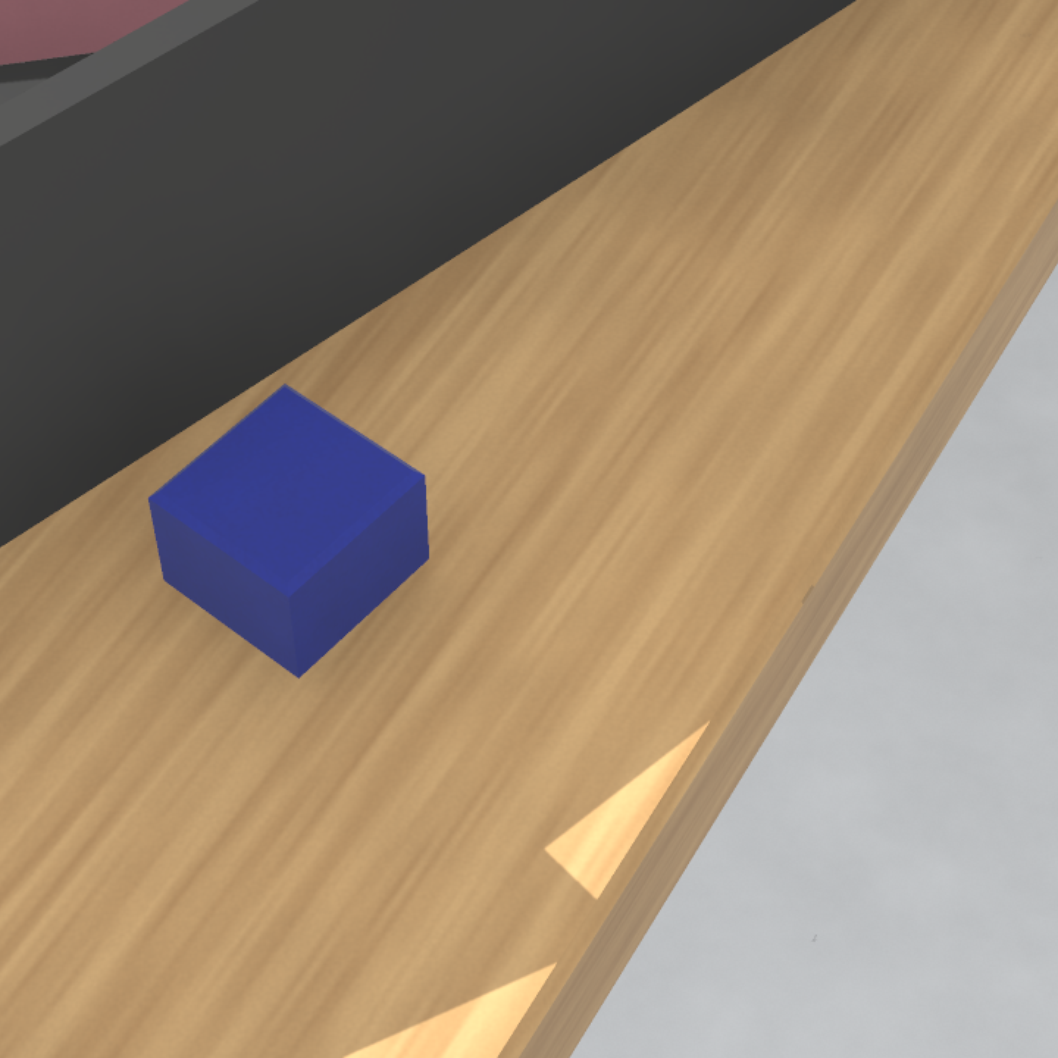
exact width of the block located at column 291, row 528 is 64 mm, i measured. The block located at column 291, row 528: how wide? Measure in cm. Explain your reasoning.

Actual size = 6.4 cm (as stated)
There's nothing to calculate: the width is 6.4 cm.
